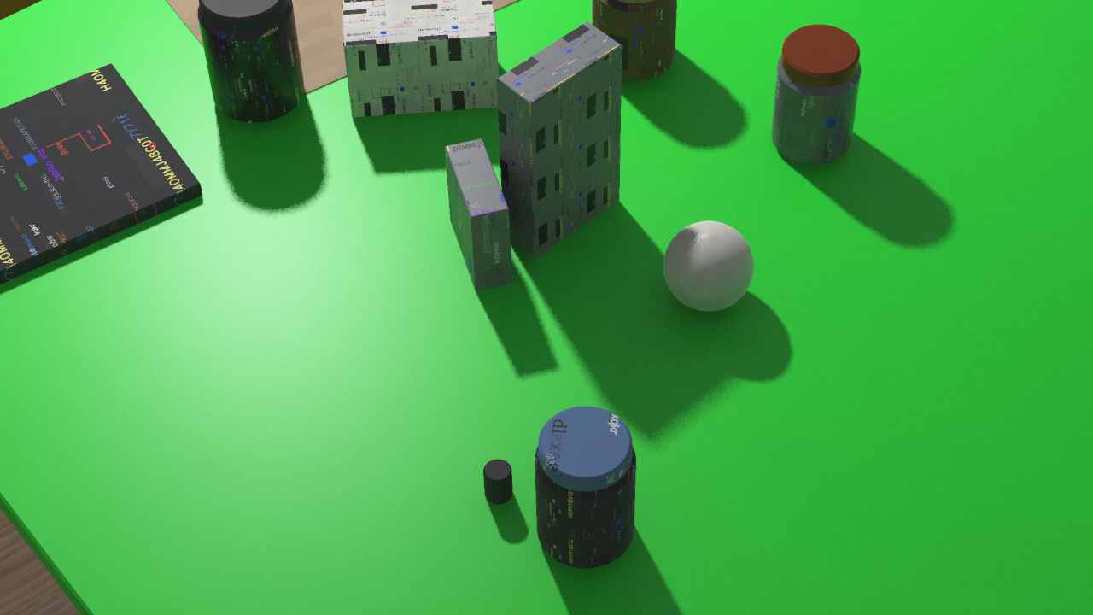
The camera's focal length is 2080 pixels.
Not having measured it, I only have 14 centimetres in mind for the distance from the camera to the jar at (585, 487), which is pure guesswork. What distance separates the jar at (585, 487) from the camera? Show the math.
Real span ≈ 6.4 cm
Endpoints: (535, 486), (634, 486)
Apparent span = 634 − 535 = 99 px
Distance from the camera = focal length × real span ÷ apparent span = 2080 × 6.4 ÷ 99 = 134.5 cm
